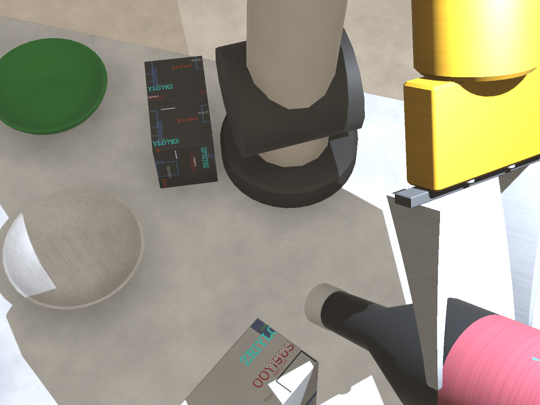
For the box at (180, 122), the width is 5.9 cm.
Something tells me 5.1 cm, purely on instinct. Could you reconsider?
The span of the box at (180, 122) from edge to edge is 5.9 cm.
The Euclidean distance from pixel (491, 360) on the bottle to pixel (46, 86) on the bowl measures 70.8 cm.
